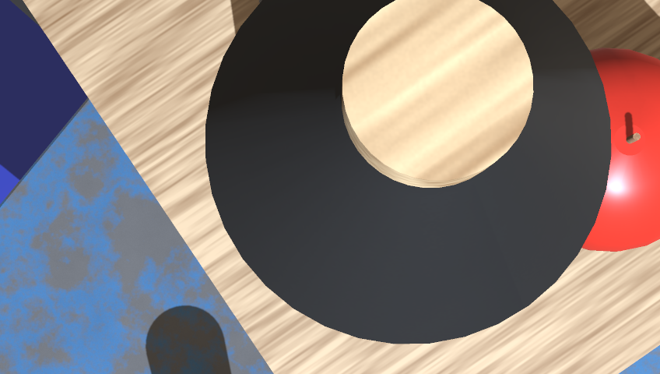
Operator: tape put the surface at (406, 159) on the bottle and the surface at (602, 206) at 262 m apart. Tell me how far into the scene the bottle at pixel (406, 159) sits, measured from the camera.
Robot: 205 mm
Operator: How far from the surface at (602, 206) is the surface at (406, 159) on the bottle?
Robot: 262 m can't be right. It looks like about 262 mm.
